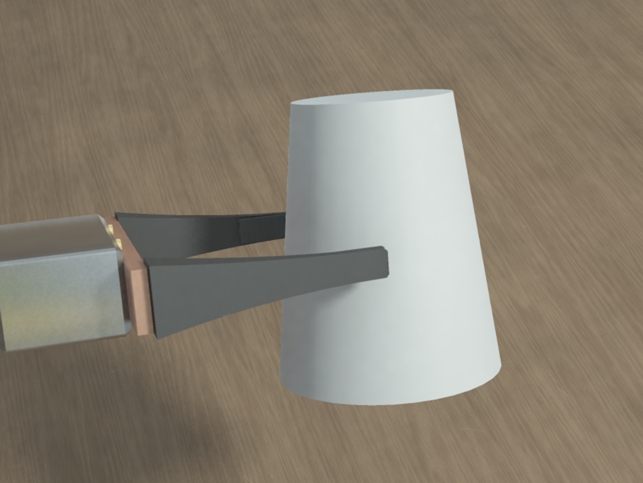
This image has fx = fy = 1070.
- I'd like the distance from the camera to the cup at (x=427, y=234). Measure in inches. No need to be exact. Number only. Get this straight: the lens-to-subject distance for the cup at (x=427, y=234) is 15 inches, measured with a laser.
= 15
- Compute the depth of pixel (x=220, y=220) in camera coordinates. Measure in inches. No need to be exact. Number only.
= 17
